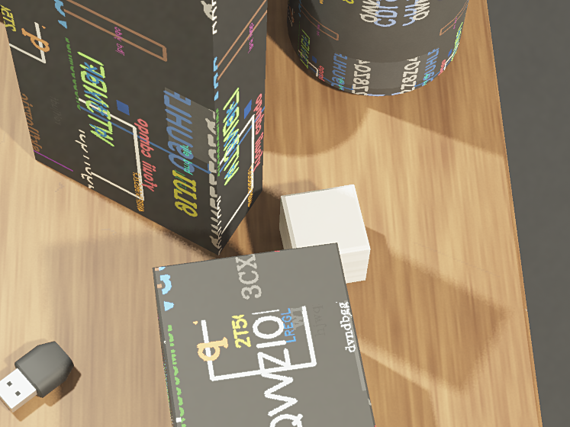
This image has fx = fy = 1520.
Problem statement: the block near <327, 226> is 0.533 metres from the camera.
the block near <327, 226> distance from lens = 0.533 metres
